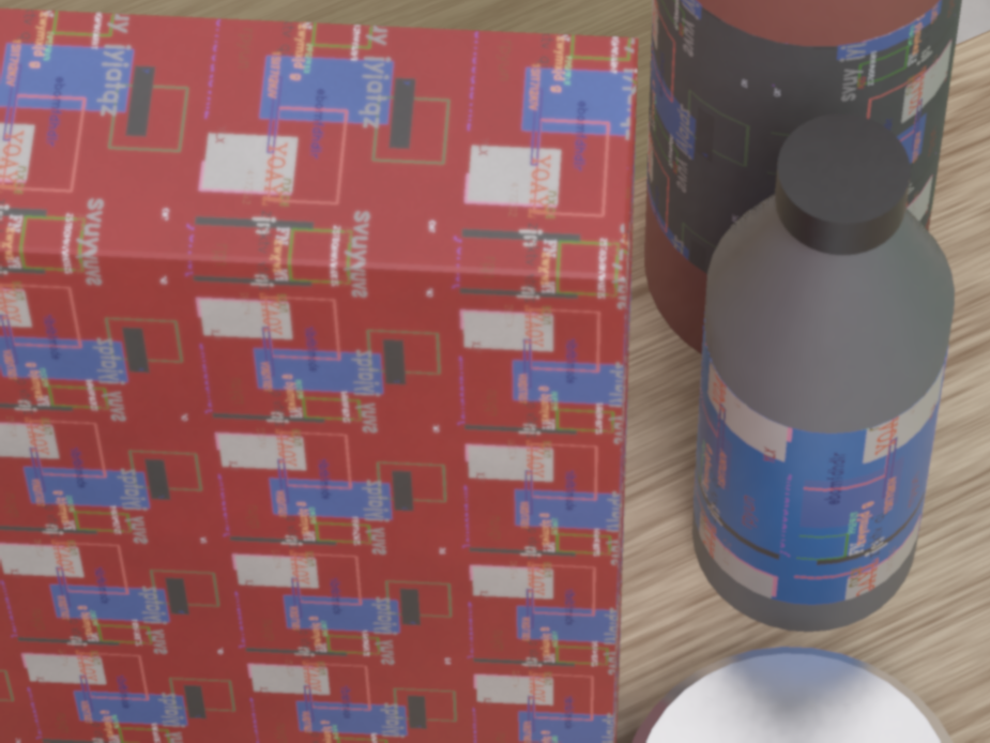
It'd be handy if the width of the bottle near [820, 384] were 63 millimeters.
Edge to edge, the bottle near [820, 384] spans 57 millimeters.
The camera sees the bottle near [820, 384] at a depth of 921 millimeters.
